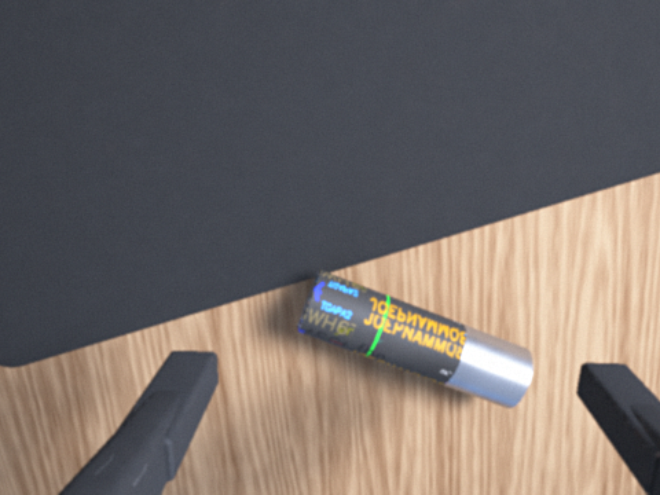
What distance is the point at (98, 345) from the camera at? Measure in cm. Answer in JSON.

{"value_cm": 17.6}

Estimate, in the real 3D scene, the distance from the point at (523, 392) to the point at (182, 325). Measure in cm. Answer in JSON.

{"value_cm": 10.2}

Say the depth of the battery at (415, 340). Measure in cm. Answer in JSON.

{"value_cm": 14.8}

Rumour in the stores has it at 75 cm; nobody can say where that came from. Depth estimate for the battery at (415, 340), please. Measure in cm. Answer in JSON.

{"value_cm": 14.8}

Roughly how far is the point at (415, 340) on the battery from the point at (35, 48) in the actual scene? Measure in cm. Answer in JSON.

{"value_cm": 12.7}

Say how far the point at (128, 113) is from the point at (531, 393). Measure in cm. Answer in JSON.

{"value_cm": 14.5}

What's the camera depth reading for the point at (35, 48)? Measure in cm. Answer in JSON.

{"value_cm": 15}

